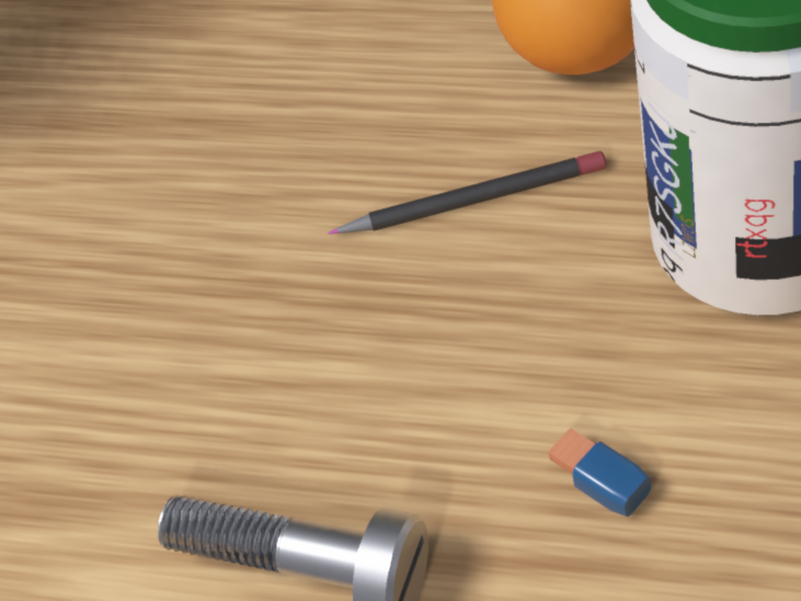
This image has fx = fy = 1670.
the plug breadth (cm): 1.8
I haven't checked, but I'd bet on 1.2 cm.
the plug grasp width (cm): 1.8
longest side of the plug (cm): 3.7
